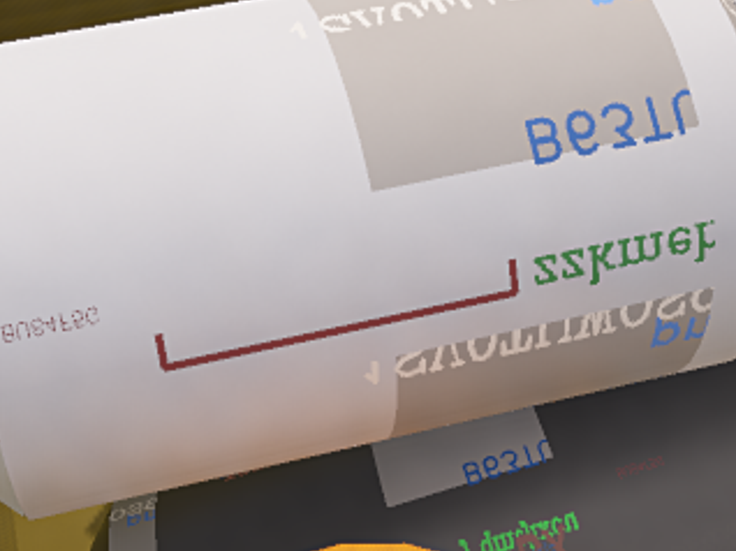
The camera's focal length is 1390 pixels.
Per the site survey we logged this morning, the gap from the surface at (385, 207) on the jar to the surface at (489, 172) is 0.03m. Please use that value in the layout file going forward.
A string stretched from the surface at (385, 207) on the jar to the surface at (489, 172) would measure 0.03m.
